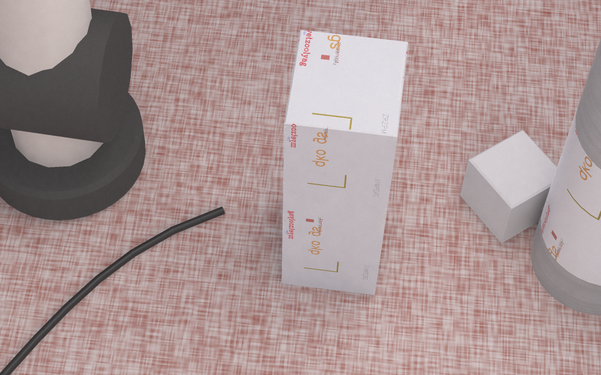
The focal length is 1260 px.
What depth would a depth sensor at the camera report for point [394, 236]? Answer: 89.1 cm
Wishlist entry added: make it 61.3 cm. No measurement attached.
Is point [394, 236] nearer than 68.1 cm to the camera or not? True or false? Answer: false
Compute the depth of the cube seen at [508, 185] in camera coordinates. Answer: 85.9 cm
